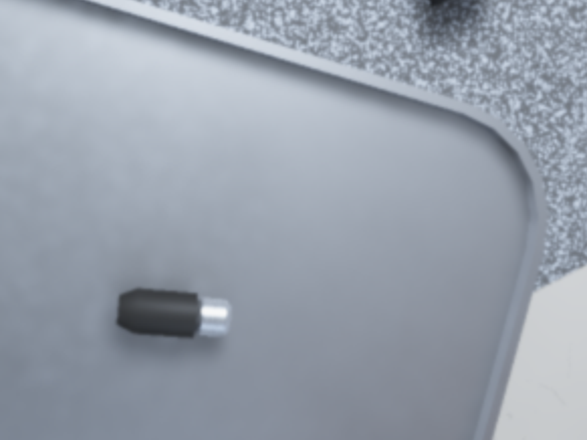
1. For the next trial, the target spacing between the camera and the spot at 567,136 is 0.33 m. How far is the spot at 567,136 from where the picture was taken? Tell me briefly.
Approximately 0.428 m.
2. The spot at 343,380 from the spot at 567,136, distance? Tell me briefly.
Roughly 0.149 m.
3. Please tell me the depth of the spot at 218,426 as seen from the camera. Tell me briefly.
Roughly 0.402 m from the viewpoint.
